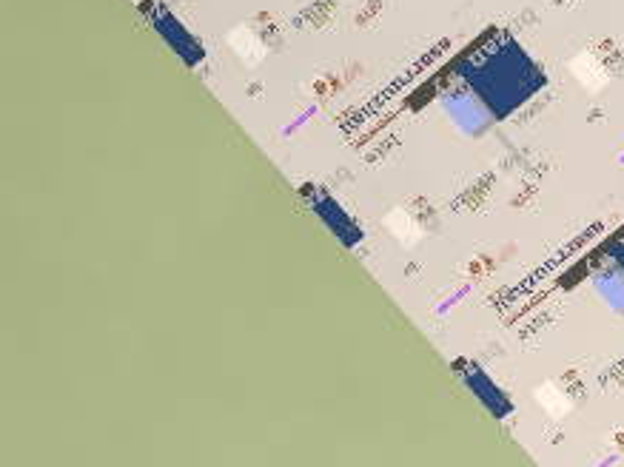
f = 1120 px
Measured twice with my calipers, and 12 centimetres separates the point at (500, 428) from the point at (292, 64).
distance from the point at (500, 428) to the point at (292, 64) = 12 centimetres
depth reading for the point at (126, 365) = 33 centimetres
